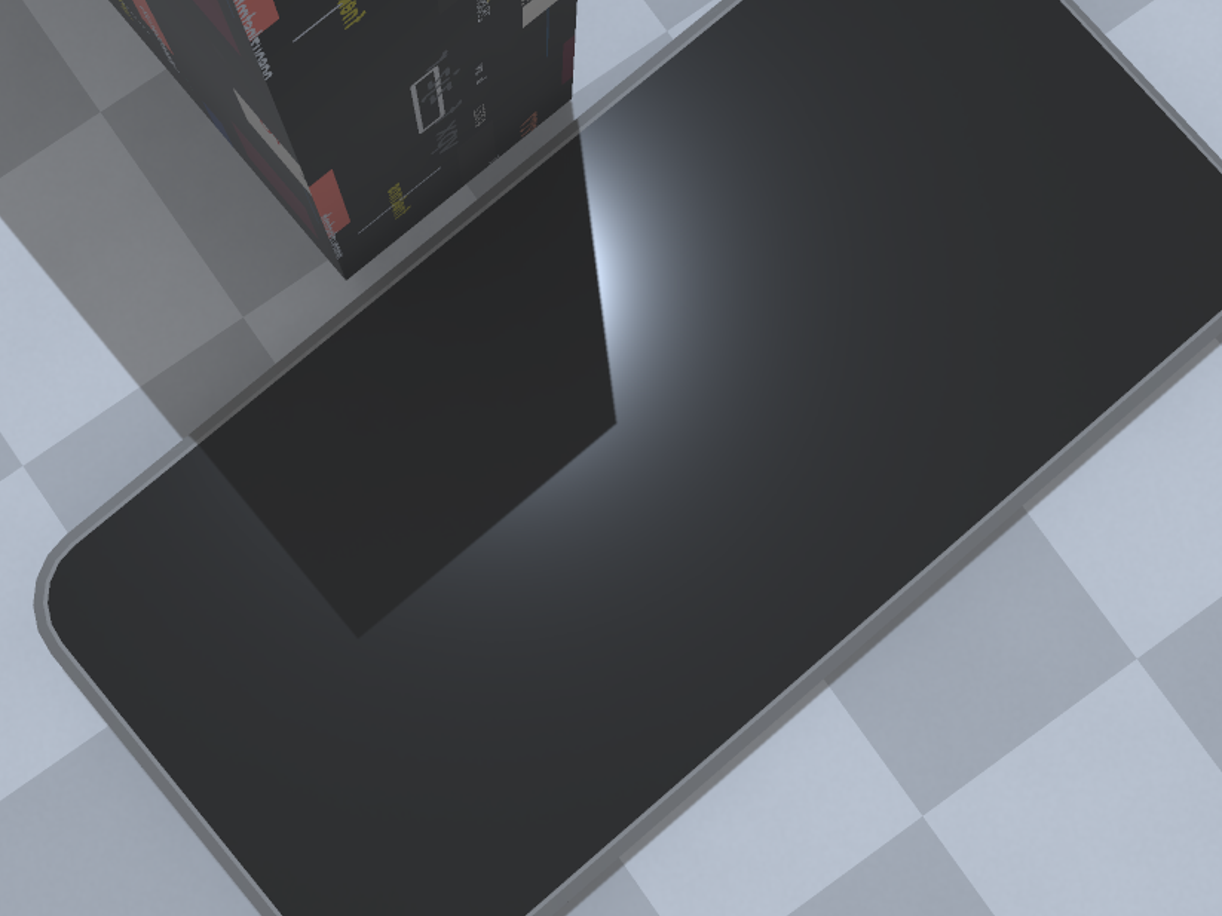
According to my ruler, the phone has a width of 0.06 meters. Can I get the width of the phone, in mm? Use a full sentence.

Measured across, the phone comes to 60 mm.

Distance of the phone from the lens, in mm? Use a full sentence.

The depth of the phone is 198 mm.

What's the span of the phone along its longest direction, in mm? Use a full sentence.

The true length of the phone, not its pixel size, is 124 mm.

